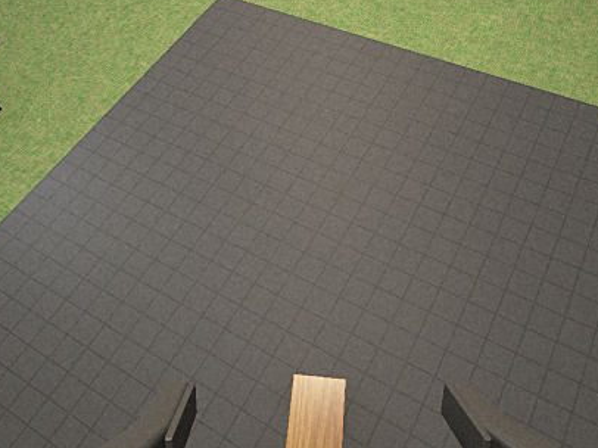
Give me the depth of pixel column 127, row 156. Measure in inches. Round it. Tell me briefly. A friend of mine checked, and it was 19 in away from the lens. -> Measured from the camera, pixel column 127, row 156 is 19 in away.
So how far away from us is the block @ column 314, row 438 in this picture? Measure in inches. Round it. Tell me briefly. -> The distance between the lens and the block @ column 314, row 438 is 11 in.
